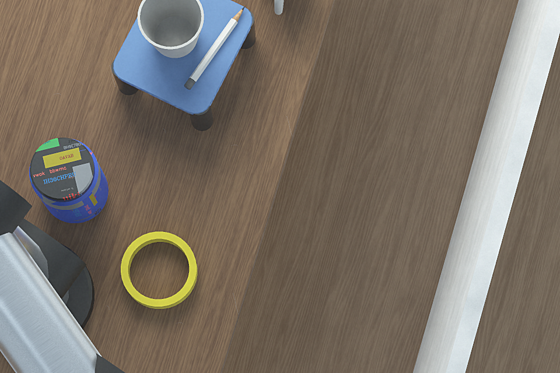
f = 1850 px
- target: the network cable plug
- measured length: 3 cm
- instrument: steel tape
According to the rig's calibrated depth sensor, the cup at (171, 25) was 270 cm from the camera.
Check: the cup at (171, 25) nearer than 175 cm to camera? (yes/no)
No.
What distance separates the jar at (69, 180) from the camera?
Approx. 259 cm.
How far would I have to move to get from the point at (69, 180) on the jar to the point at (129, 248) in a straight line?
Approx. 18 cm.
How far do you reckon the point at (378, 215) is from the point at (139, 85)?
Approx. 97 cm.
